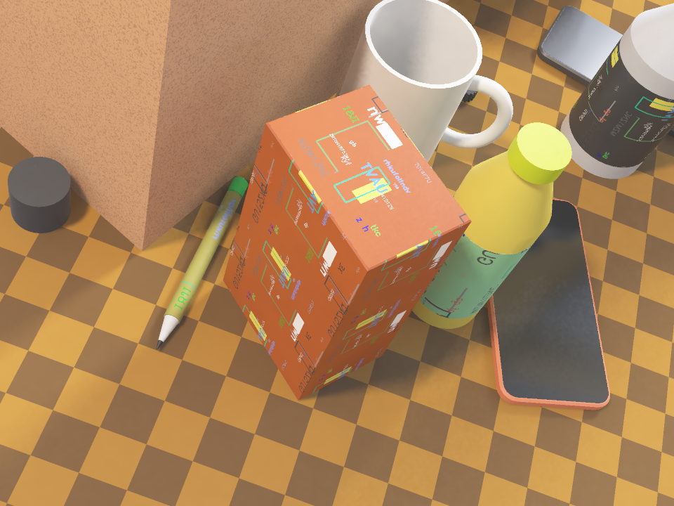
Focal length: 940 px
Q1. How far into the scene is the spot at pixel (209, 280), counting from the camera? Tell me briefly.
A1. The spot at pixel (209, 280) sits 58.5 cm from the camera.

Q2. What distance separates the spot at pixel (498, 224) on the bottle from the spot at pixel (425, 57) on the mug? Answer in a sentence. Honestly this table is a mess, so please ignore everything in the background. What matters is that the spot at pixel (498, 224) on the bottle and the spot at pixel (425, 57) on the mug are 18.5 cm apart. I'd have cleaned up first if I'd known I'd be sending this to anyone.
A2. Measured in 3D, the distance from the spot at pixel (498, 224) on the bottle to the spot at pixel (425, 57) on the mug is 18.5 cm.

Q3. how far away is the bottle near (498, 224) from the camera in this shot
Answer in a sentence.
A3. Measured from the camera, the bottle near (498, 224) is 49.4 cm away.

